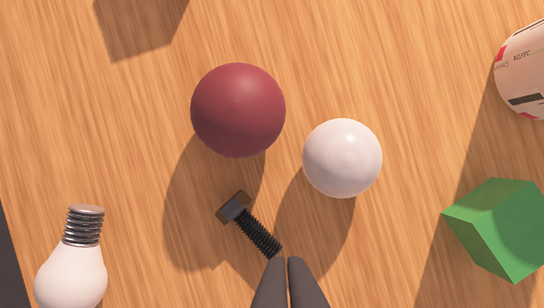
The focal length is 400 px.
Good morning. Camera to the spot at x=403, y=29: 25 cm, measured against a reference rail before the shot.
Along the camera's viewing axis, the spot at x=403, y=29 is 25 cm out.
